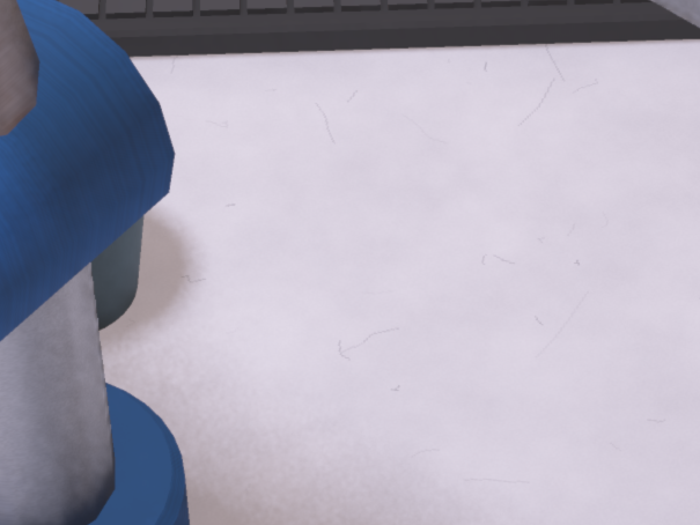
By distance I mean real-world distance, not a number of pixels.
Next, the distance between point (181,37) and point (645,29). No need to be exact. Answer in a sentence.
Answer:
They're about 19 cm apart.
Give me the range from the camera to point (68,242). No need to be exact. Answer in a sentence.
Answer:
That's 78 cm.
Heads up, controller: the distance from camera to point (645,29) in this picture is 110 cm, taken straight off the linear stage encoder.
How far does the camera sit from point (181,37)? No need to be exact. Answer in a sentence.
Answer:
It's 110 cm away.
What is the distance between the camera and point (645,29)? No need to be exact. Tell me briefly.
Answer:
Based on your figure, 110 cm.
